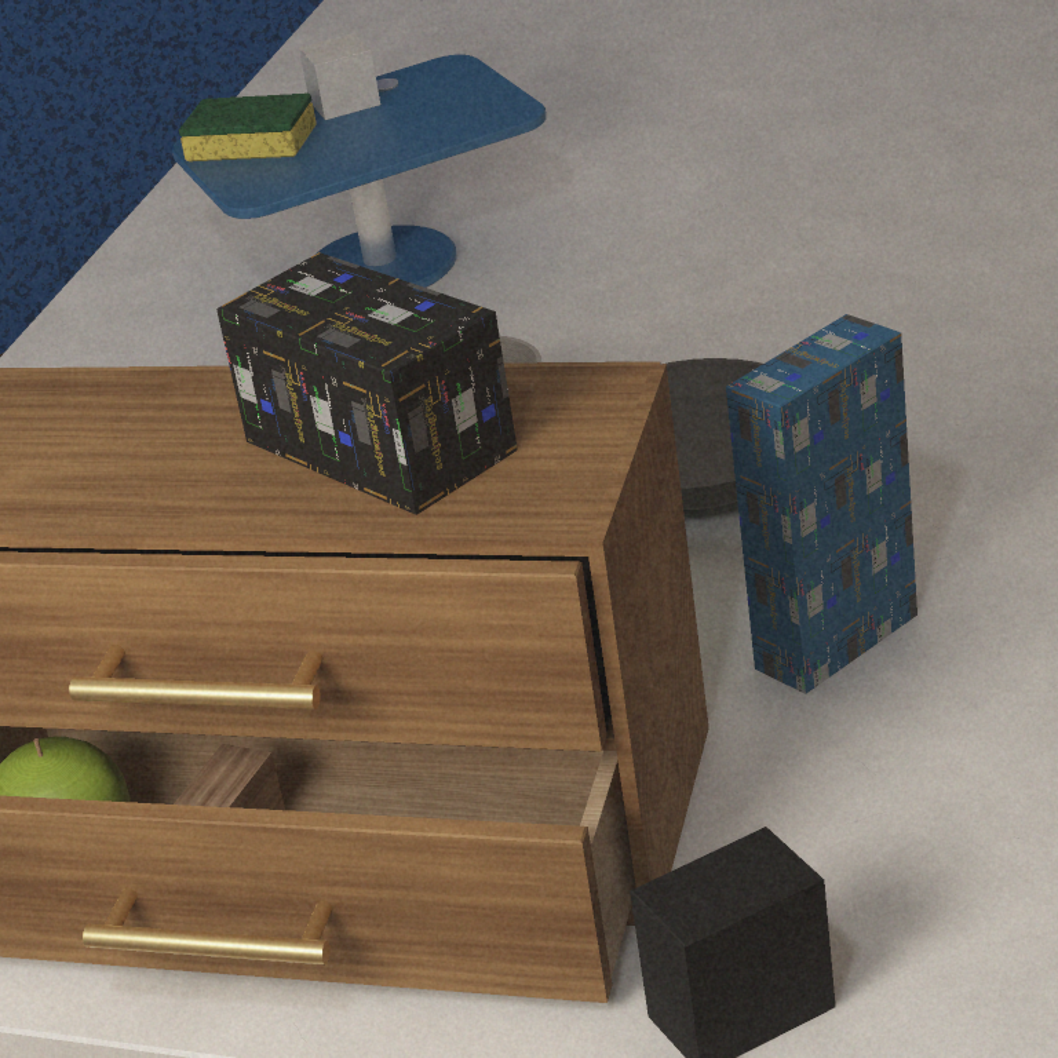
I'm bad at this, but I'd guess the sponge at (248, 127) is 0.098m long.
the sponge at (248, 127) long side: 0.1m
